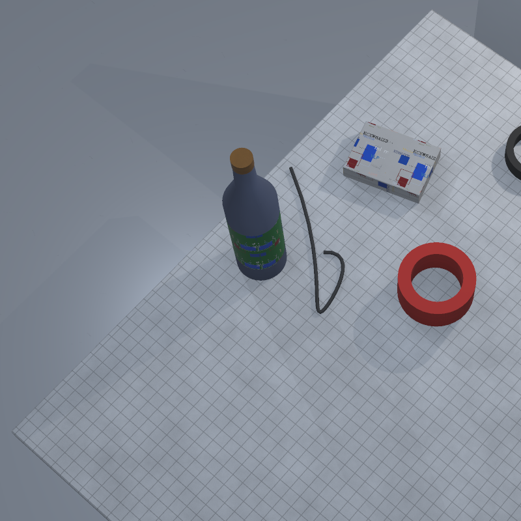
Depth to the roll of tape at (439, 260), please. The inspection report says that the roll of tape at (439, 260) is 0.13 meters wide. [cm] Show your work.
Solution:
Actual size ≈ 13.0 cm (given)
Opposite edges: (397, 284), (475, 284)
Size in pixels = 475 - 397 = 78 px
Focal length ≈ 1220 px
Depth = focal length × actual size / size in pixels = 1220 × 13.0 / 78 = 203.3 cm
